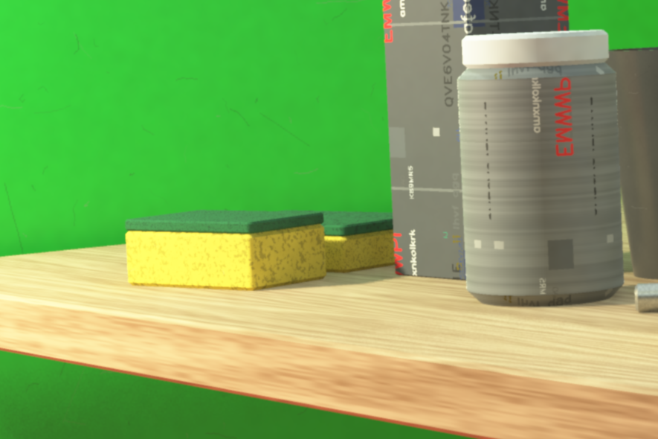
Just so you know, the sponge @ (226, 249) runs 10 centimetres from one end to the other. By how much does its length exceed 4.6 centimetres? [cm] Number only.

5.4

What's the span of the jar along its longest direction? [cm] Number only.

11.8

